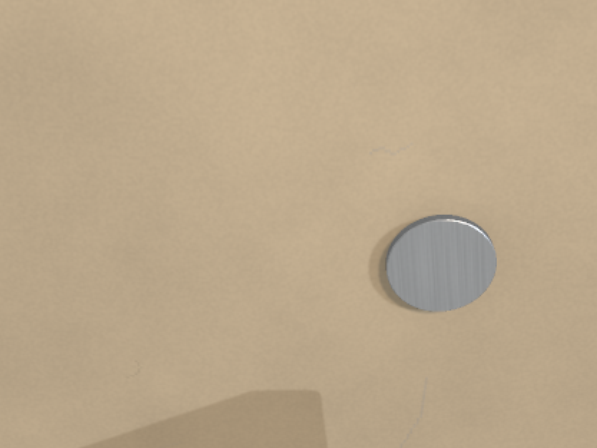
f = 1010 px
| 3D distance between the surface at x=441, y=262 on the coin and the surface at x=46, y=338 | 7.3 cm |
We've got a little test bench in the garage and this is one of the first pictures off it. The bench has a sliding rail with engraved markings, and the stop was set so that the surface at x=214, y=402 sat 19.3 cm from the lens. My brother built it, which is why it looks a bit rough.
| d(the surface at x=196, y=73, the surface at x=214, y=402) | 6.7 cm |
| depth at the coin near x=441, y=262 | 17.4 cm |
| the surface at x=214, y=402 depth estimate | 19.3 cm |
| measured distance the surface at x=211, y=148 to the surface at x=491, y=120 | 4.6 cm |
